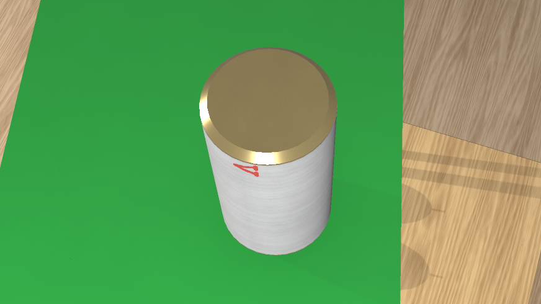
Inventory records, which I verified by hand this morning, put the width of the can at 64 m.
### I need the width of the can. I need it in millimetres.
It looks closer to 64mm, so I'd double-check that 64 m.

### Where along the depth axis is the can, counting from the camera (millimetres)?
roughly 376mm

